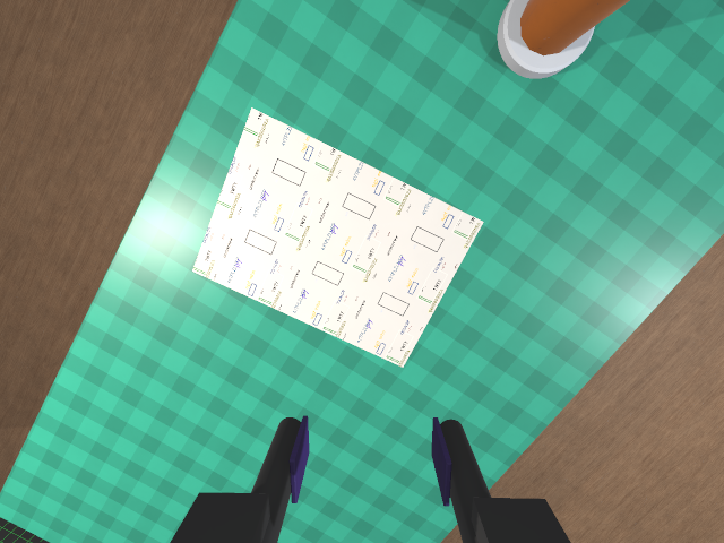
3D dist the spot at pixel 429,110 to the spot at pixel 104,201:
132.6 cm
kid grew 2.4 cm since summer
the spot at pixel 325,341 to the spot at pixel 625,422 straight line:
150.2 cm
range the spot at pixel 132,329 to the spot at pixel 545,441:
152.7 cm
